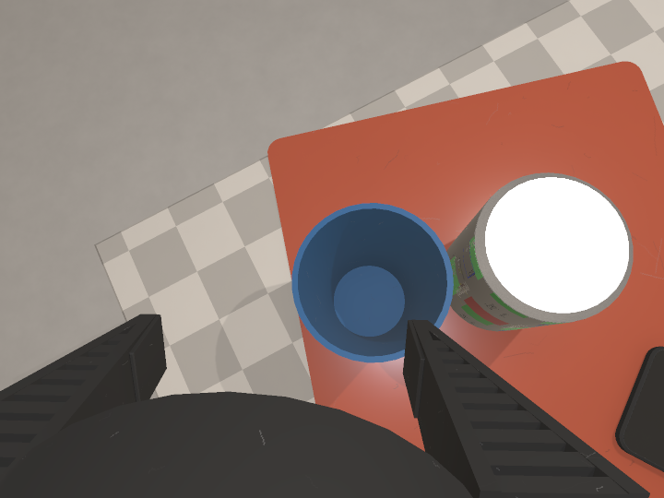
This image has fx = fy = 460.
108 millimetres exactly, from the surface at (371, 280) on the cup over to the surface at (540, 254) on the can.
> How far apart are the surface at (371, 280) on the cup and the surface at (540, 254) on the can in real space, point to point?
108 millimetres
